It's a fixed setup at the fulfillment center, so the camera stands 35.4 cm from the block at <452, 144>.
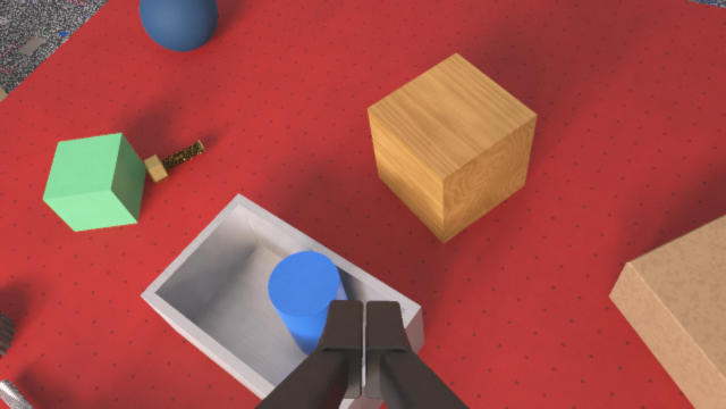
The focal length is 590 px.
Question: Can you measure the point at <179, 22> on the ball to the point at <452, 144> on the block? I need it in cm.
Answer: 27.8

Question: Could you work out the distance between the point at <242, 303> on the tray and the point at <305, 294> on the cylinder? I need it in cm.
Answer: 9.1

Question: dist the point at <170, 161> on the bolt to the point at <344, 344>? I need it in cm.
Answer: 34.3

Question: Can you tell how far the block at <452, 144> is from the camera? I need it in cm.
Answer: 35.4

